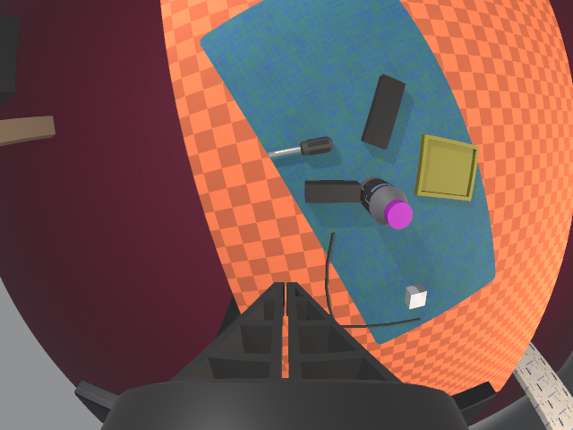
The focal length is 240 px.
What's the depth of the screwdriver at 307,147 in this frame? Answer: 30.7 cm
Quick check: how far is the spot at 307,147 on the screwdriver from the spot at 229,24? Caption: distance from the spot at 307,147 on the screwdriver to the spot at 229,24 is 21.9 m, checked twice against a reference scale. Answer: 21.9 m can't be right. It looks like about 21.9 cm.
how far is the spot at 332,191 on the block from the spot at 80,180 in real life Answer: 158.3 cm
